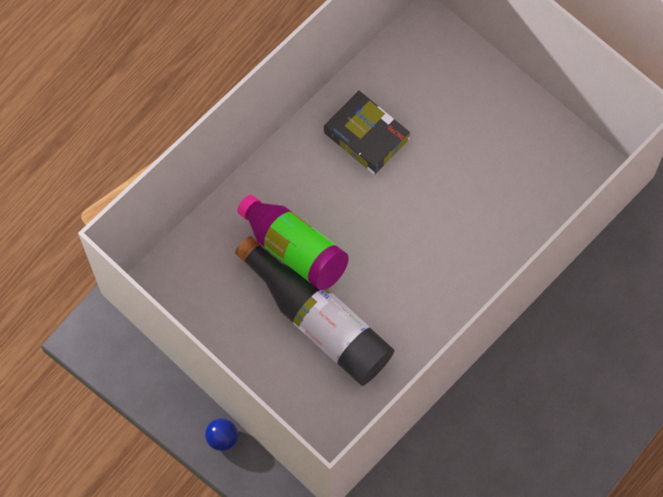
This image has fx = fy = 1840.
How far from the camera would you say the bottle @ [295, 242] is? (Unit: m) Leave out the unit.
2.2
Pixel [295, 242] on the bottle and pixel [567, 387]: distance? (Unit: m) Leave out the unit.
0.4
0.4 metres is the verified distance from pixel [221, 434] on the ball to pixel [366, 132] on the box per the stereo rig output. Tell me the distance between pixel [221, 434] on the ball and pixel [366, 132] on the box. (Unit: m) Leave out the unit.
0.4
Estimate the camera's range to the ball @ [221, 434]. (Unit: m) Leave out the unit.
2
